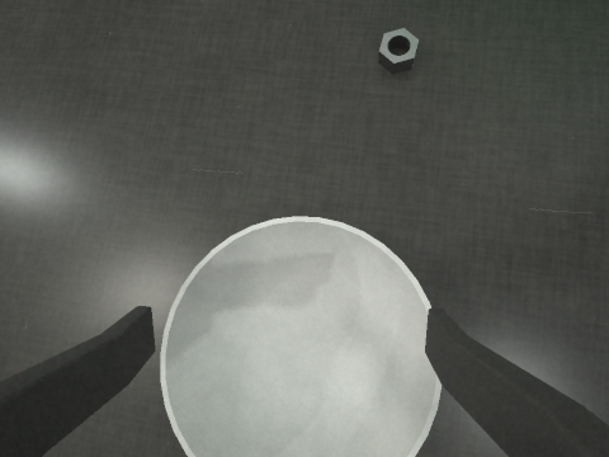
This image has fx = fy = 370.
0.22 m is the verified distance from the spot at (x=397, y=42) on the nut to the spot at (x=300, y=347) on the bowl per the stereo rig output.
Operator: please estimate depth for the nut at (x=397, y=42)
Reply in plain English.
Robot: The depth is 0.262 m.
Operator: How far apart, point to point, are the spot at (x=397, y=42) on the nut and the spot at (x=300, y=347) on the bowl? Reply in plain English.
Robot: The answer is 0.22 m.
